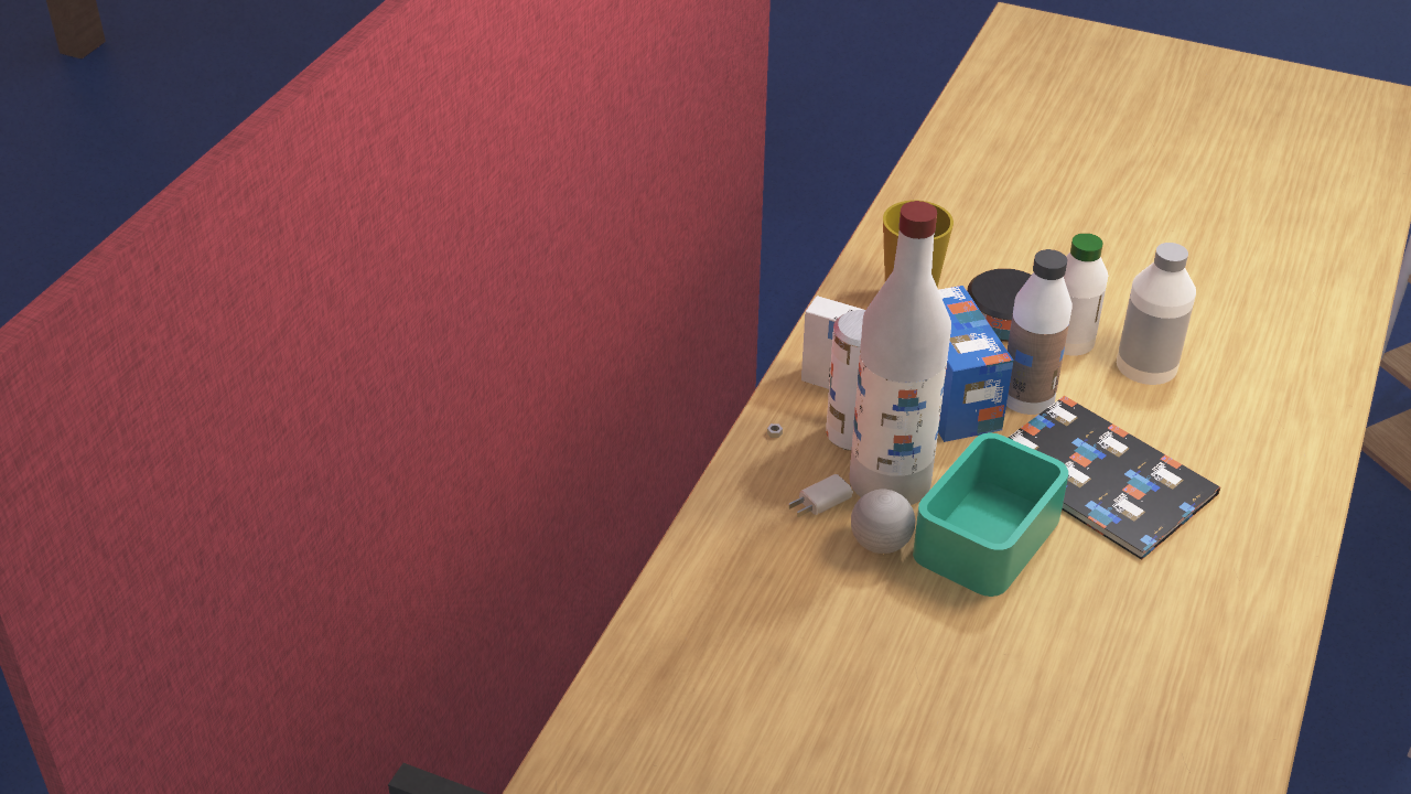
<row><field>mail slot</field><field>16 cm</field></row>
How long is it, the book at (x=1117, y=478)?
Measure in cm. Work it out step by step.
Depth ~ 163.9 cm
Edges: (1022, 428), (1183, 524)
Span in pixels = sqrt((1183 - 1022)**2 + (524 - 428)**2) = 187 px
Focal length ~ 1770 px
Actual span = depth * span in pixels / focal length = 163.9 * 187 / 1770 = 17.3 cm
